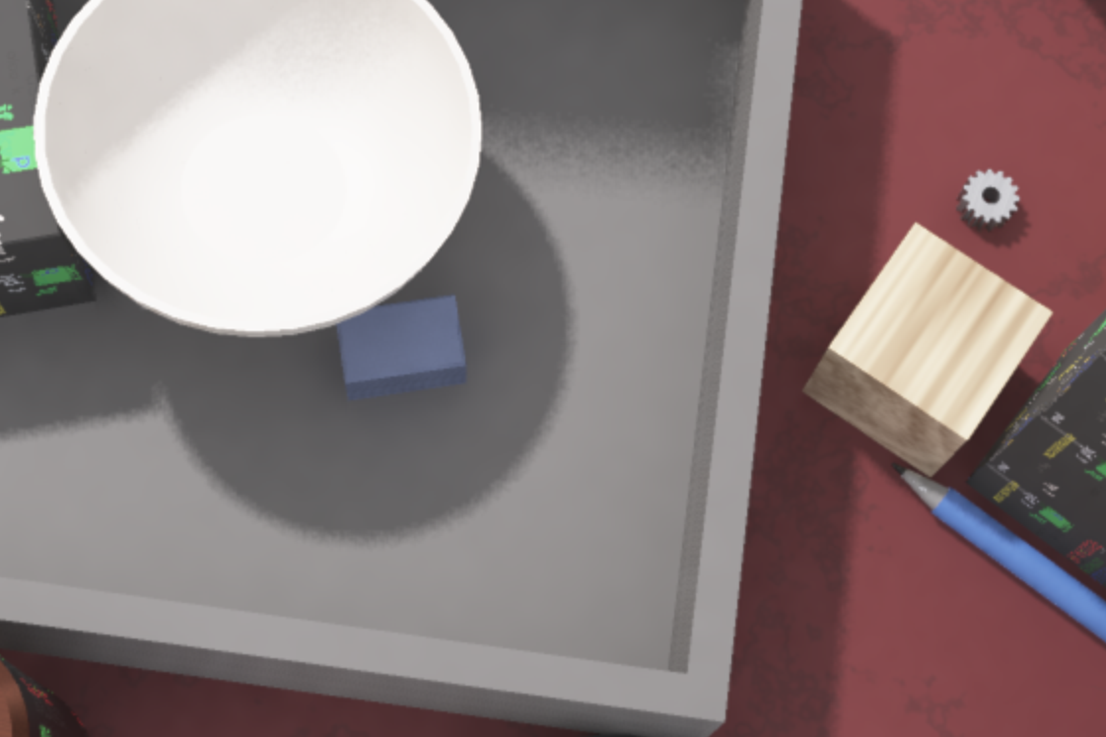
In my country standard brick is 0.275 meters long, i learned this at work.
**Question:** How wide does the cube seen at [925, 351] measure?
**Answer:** Looks like 0.053 meters.

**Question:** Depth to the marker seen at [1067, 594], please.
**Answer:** Estimated at 0.706 meters.

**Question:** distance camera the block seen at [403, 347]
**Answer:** 0.707 meters, roughly.

